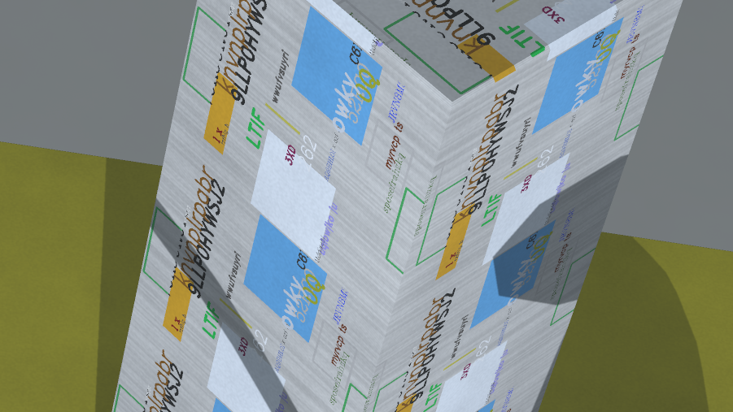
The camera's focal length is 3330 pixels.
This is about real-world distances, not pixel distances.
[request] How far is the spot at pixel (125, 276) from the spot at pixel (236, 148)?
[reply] 0.173 m
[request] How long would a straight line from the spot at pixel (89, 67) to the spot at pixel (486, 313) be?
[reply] 1.18 m
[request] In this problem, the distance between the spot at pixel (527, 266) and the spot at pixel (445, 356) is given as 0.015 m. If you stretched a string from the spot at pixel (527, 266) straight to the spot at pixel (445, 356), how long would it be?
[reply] 0.015 m
